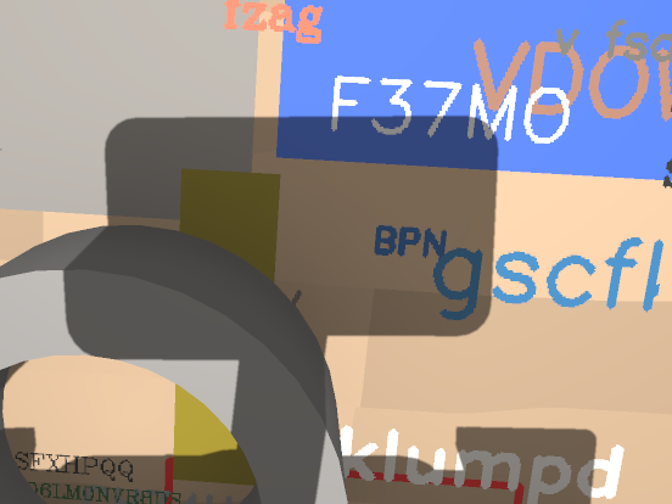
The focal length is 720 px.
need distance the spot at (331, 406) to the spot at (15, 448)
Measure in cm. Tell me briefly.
Just about 9.6 cm.
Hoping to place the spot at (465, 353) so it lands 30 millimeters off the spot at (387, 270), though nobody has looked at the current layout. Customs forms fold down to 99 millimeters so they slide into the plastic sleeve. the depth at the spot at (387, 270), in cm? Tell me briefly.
The depth is 18.9 cm.
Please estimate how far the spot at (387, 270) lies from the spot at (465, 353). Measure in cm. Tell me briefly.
About 3.1 cm, straight-line.
